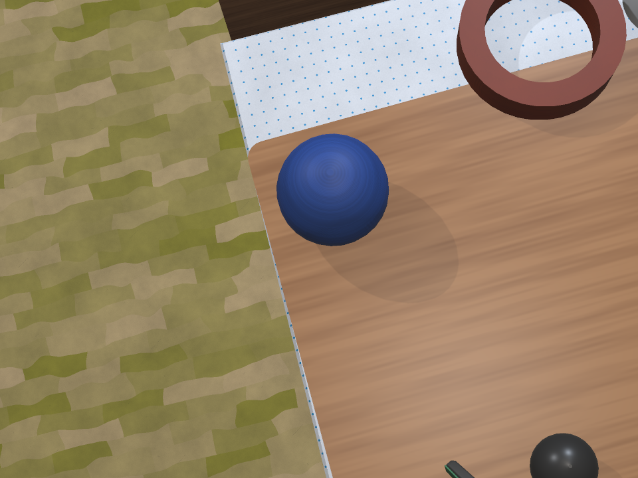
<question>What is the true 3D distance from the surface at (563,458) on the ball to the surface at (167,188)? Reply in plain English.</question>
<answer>The direct distance between the surface at (563,458) on the ball and the surface at (167,188) works out to 111.4 centimeters.</answer>
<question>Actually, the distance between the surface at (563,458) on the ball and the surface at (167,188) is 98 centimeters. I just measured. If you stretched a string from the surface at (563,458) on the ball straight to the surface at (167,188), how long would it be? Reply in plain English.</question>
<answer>The segment joining the surface at (563,458) on the ball and the surface at (167,188) has a length of 98 centimeters.</answer>
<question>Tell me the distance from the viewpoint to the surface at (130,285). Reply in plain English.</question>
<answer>Along the camera's viewing axis, the surface at (130,285) is 136.3 centimeters out.</answer>
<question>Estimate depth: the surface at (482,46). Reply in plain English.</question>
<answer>Measured from the camera, the surface at (482,46) is 57 centimeters away.</answer>
